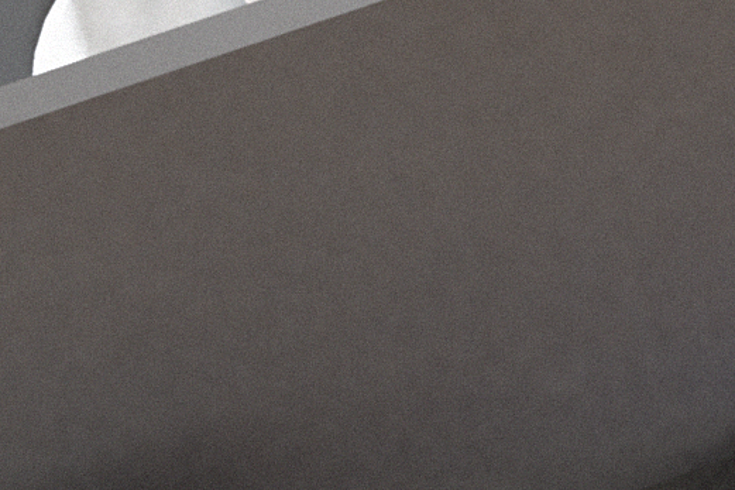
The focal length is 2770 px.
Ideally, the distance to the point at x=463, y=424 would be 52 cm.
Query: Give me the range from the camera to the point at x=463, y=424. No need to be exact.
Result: The camera is 57 cm from the point at x=463, y=424.
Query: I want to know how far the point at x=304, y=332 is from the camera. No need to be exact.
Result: Close to 51 cm.
